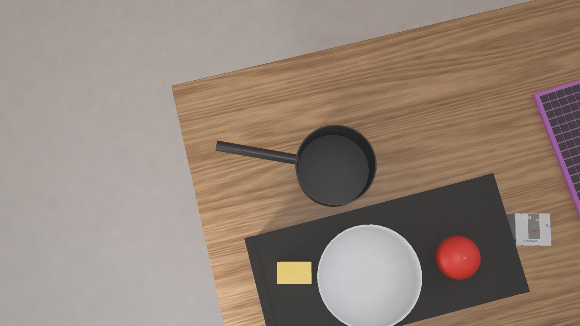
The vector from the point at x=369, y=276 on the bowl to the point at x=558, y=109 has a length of 0.623 m.
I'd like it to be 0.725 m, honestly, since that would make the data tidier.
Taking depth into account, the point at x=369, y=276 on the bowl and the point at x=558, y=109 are 0.623 m apart.
